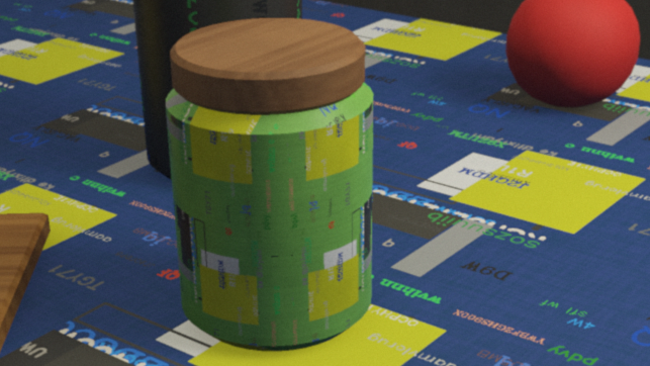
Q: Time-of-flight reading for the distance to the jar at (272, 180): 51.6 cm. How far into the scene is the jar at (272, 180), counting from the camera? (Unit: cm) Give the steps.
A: Distance from the camera ≈ 51.6 cm (your figure)
No estimate is needed, so the answer is 51.6 cm.
